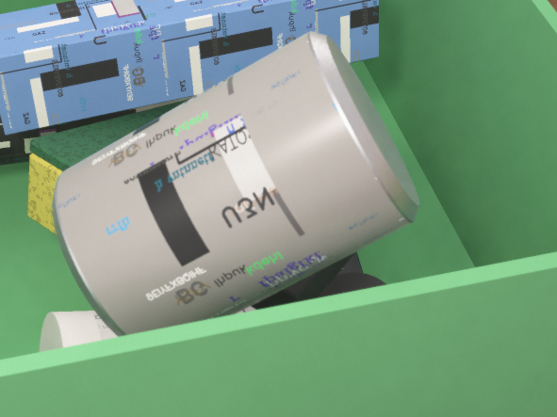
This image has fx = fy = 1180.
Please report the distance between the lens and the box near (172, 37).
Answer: around 53.9 centimeters
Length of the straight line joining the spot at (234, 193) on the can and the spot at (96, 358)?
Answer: around 6.8 centimeters
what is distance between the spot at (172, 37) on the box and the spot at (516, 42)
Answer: around 15.5 centimeters
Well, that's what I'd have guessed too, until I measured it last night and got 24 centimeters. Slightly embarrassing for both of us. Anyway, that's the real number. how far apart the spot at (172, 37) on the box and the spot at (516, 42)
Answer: 24 centimeters
